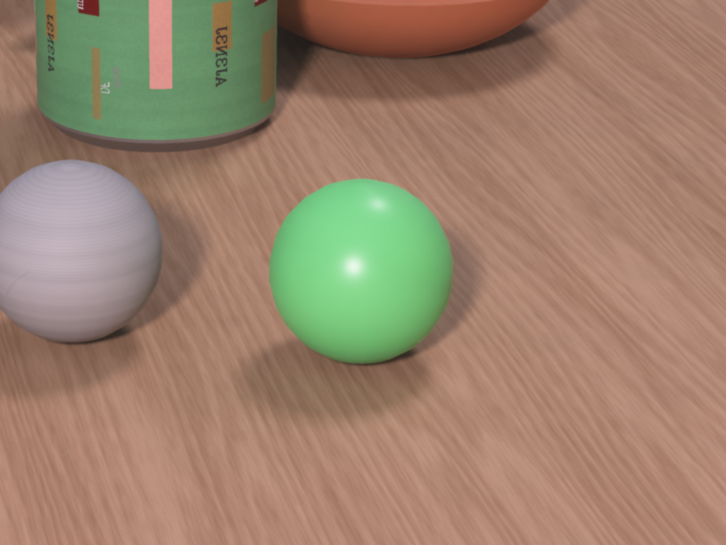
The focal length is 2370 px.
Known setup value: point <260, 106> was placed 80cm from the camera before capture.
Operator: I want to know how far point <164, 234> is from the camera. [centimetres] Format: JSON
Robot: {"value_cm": 72.2}
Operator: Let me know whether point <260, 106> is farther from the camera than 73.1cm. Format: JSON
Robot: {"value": true}
